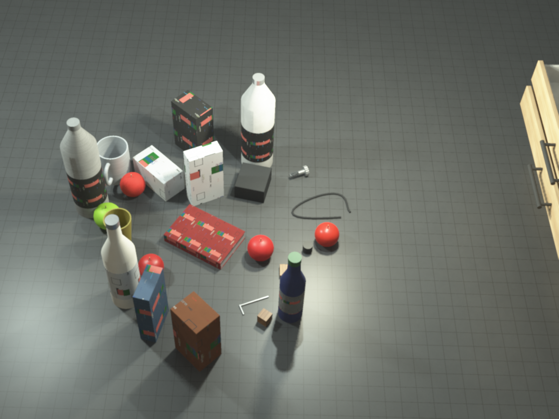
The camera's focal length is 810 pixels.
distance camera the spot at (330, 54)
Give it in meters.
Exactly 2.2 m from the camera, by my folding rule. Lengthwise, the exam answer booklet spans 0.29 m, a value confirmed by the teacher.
2.2
